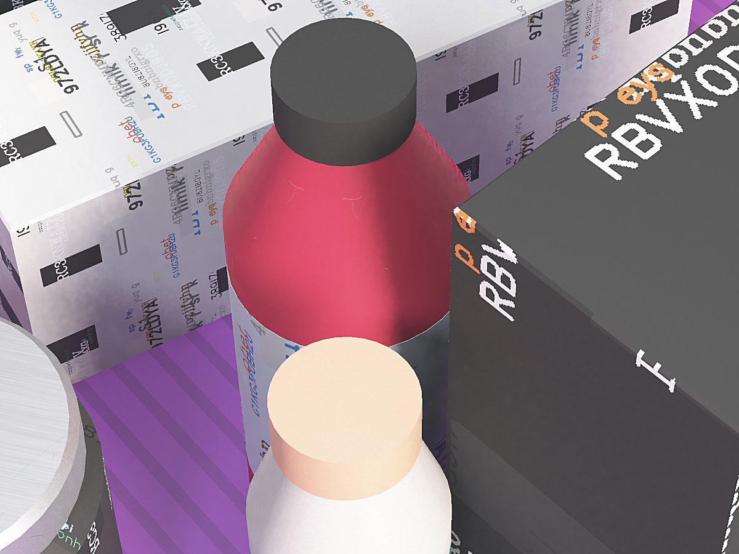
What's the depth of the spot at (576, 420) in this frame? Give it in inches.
15.9 inches
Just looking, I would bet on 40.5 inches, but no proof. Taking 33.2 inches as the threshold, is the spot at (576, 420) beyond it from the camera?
no
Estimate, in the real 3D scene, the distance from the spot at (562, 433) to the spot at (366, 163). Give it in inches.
2.8 inches
